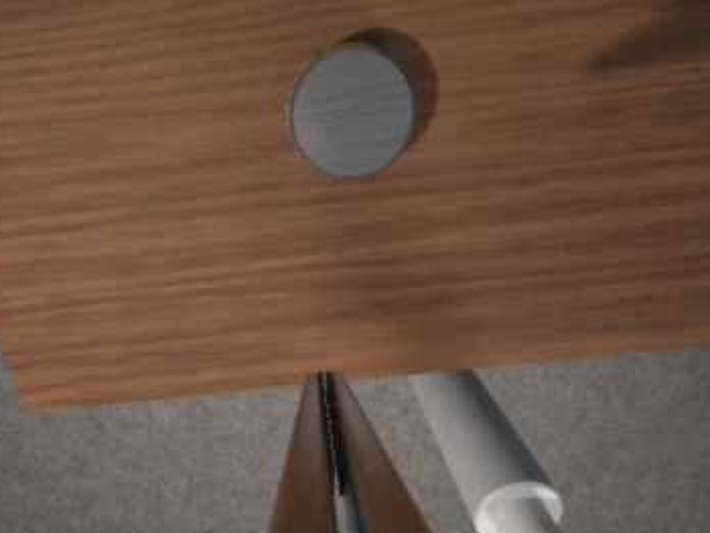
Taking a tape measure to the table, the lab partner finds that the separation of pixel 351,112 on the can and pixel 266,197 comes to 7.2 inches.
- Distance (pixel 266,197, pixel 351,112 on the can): 7.2 inches.
